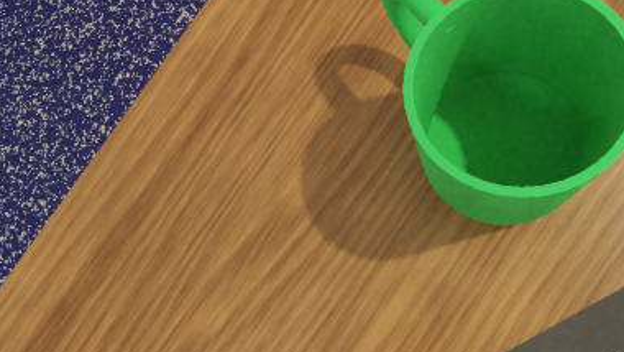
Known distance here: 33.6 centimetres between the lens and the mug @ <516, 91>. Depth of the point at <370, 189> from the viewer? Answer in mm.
approximately 353 mm
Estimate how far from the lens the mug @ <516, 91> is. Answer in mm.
336 mm
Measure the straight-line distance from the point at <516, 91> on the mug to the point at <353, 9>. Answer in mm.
approximately 119 mm
